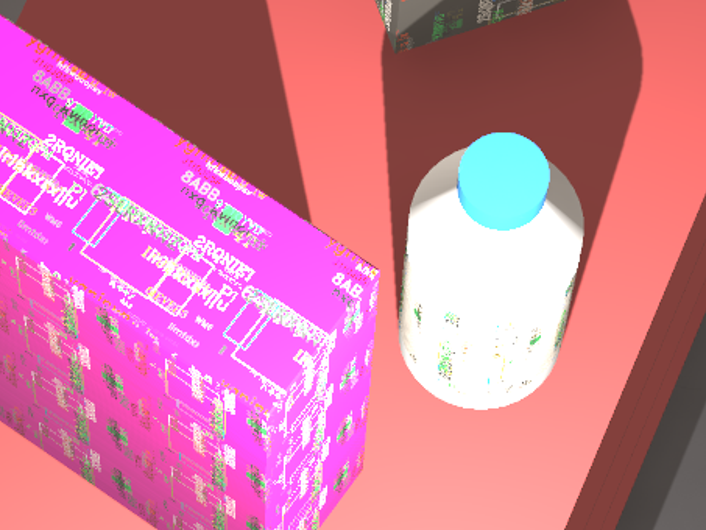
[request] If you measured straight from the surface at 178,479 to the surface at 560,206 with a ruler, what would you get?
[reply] The vector from the surface at 178,479 to the surface at 560,206 has a length of 0.16 metres.
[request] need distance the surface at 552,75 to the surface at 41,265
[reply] The surface at 552,75 and the surface at 41,265 are 0.32 metres apart.
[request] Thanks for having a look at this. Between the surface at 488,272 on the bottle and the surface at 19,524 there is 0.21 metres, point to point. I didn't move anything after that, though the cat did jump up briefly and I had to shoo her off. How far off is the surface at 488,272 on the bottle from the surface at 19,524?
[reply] As the crow flies, the surface at 488,272 on the bottle to the surface at 19,524 is 0.21 metres.
